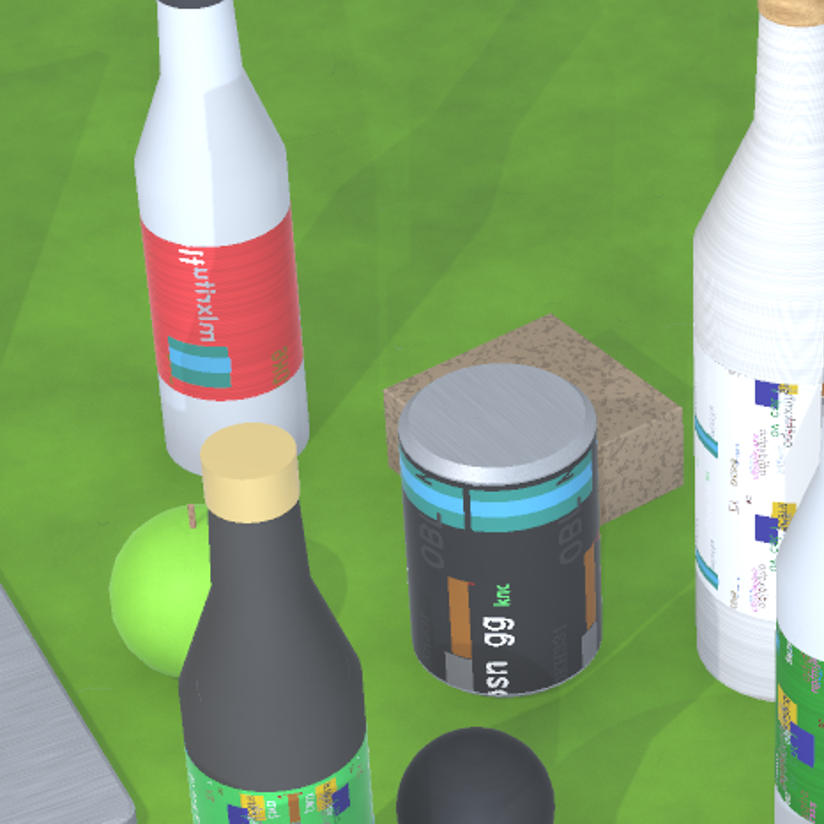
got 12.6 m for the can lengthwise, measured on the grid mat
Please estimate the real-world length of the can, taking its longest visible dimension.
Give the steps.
12.6 m can't be right, so I'll go by the picture.
Distance from the camera ≈ 140.8 cm
Endpoints: (495, 365), (505, 695)
Span in the image = √((505 − 495)² + (695 − 365)²) = 330 px
Focal length ≈ 3710 px
True span = distance from the camera × span in the image ÷ focal length = 140.8 × 330 ÷ 3710 = 12.5 cm
